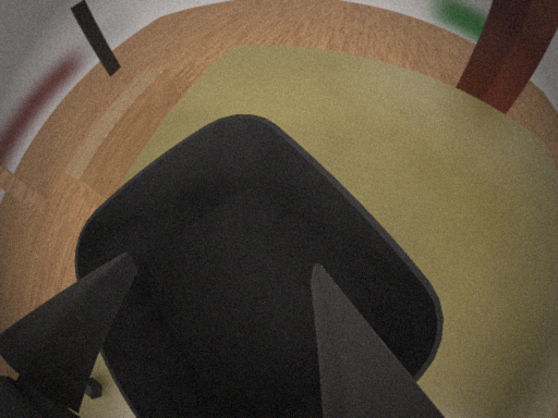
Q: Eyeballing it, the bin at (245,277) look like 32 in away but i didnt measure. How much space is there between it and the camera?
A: It's roughly 6.8 in from the lens.
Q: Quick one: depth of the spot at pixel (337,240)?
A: Somewhere near 5.8 in.
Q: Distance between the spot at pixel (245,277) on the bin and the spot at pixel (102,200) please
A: Around 54.8 in.
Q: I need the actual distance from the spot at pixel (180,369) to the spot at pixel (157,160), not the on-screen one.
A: I get 6.1 in.
